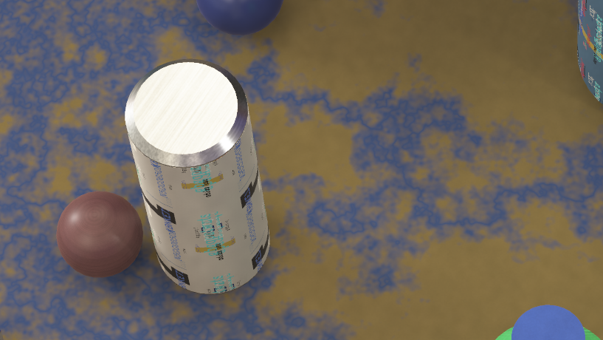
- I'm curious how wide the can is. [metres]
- 0.05 meters
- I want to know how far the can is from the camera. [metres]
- 1.36 meters
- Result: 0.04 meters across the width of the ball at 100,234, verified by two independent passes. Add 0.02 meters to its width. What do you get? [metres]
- 0.06 meters
